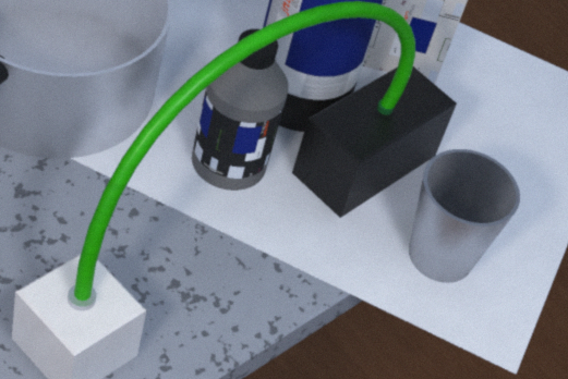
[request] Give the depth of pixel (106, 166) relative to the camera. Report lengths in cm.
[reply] 108.6
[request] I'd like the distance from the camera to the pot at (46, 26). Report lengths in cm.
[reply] 116.6
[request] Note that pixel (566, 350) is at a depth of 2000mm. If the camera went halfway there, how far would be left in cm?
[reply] 100
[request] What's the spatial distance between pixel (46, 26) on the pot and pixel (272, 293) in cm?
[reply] 30.4
